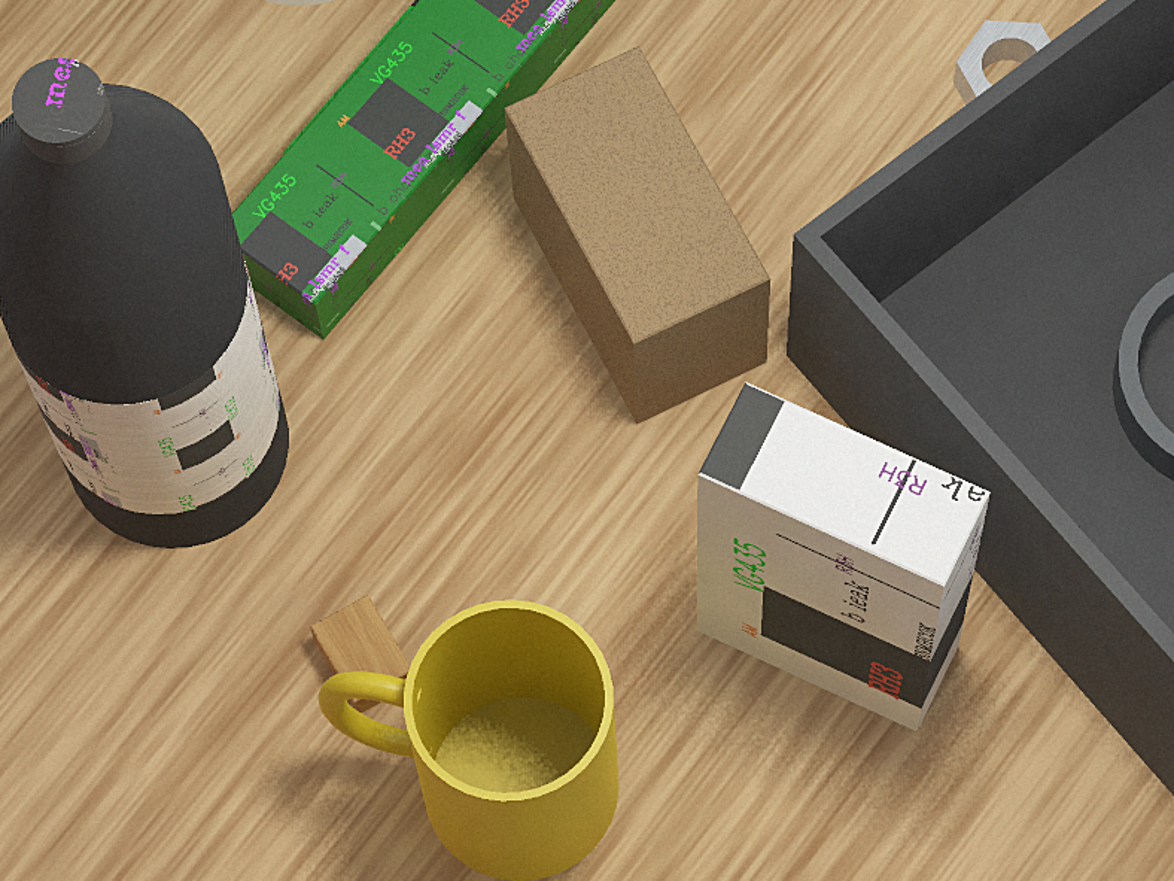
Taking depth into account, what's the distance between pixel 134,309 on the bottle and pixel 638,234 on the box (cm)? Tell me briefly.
Close to 24 centimeters.
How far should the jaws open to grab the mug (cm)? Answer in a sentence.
It's about 9 centimeters across.
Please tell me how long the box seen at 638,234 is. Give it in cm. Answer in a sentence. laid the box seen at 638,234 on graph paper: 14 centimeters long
It's 14 centimeters long.
